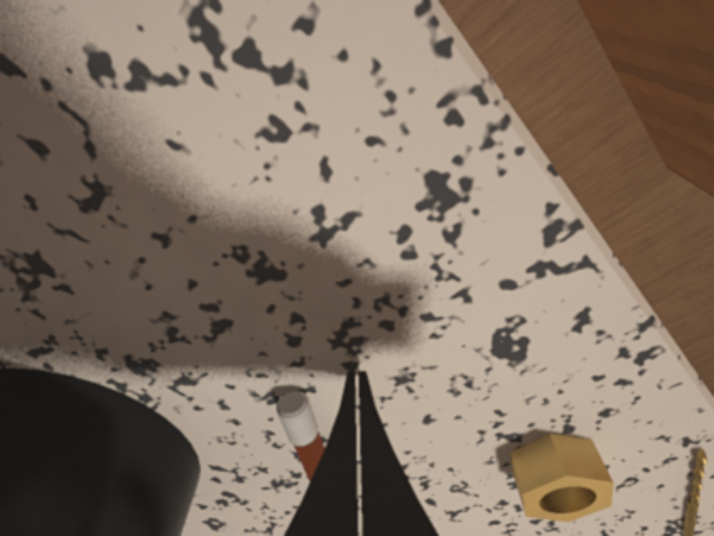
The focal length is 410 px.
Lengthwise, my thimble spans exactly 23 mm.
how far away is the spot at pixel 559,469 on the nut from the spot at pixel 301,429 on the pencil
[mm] 76
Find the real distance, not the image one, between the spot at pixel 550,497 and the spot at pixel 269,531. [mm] 111
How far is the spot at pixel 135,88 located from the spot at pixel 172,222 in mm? 27
